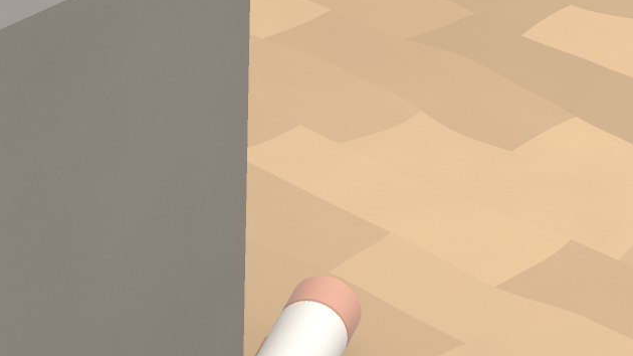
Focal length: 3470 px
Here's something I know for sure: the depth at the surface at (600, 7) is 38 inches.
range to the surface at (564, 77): 36.5 inches.
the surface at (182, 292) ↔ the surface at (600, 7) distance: 14.4 inches.
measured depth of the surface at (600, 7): 38 inches.
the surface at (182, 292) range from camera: 24.4 inches.
